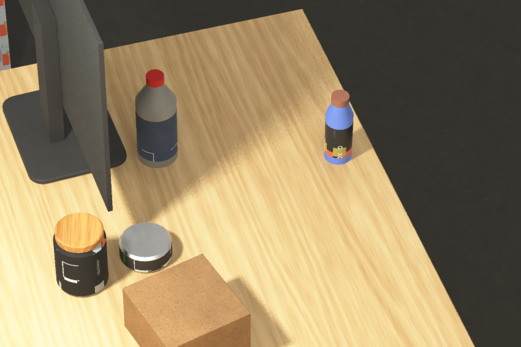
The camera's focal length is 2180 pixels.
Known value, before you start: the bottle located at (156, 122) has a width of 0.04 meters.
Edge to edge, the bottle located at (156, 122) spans 0.04 meters.
